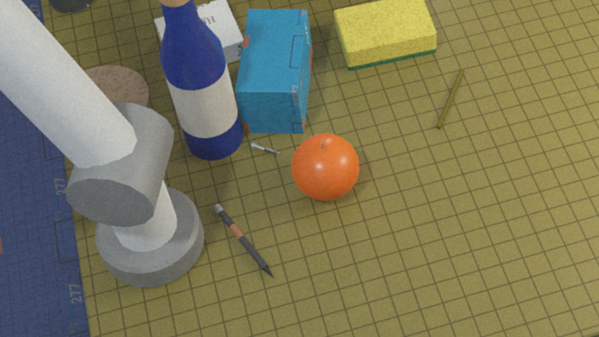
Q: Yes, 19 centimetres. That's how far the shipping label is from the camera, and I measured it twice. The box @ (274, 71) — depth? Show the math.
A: Physical size ~ 13.3 cm
Edges: (267, 132), (280, 10)
Apparent size = sqrt((280 - 267)**2 + (132 - 10)**2) = 123 px
Focal length ~ 1060 px
Depth = focal length * physical size / apparent size = 1060 * 13.3 / 123 = 114.6 cm
